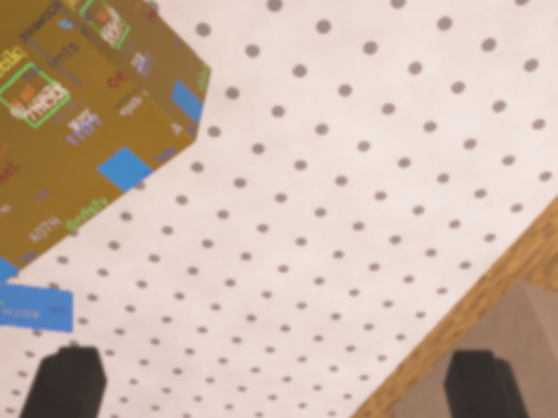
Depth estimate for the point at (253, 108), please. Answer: 374 mm
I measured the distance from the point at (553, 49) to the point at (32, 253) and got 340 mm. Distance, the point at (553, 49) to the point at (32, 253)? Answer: 340 mm
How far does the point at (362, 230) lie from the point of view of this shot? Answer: 449 mm
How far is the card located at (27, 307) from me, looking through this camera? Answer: 504 mm
